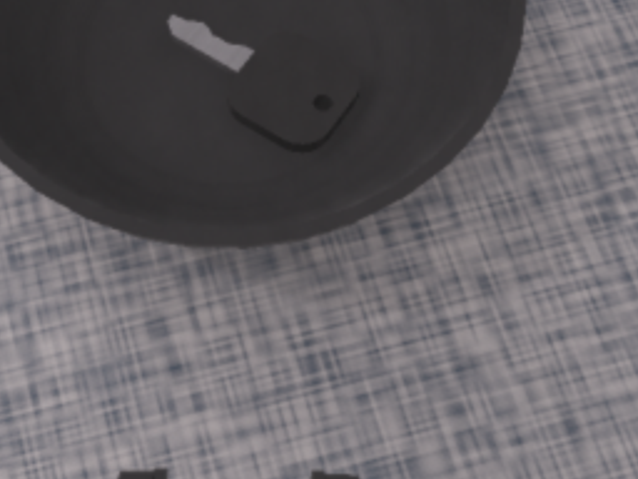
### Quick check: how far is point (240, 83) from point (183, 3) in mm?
approximately 26 mm

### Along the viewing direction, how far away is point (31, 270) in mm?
approximately 263 mm

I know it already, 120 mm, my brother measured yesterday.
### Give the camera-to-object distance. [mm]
120 mm

